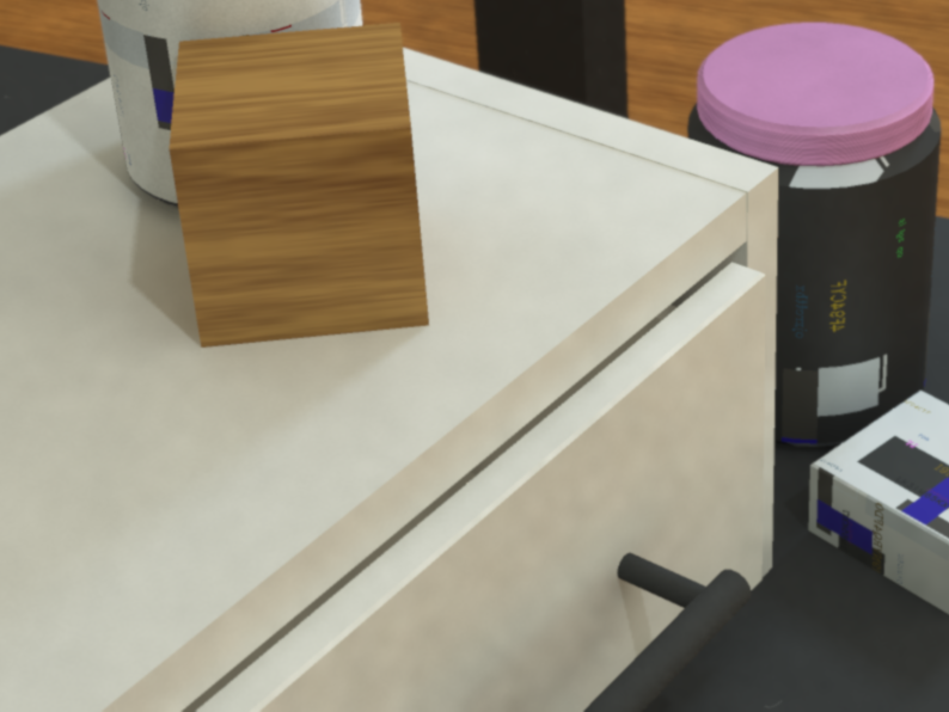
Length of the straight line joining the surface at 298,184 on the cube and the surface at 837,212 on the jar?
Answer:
22.9 cm
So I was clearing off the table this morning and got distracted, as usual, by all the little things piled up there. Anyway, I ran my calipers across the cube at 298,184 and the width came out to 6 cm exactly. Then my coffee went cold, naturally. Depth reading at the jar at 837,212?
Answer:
70.1 cm
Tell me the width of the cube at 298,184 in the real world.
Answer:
6 cm
